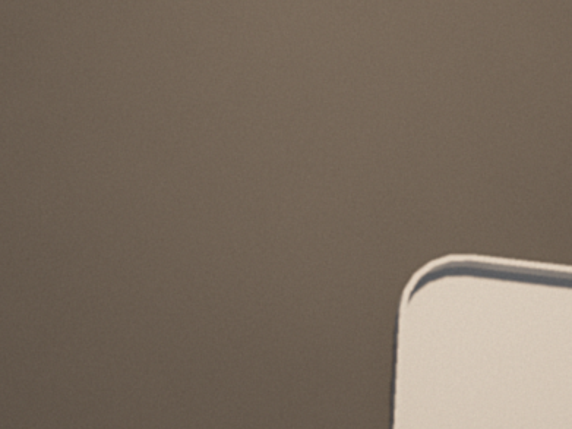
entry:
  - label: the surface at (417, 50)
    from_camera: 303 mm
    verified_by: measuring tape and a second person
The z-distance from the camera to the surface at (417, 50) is 303 mm.
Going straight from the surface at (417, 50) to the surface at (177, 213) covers 103 mm.
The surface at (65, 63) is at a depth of 293 mm.
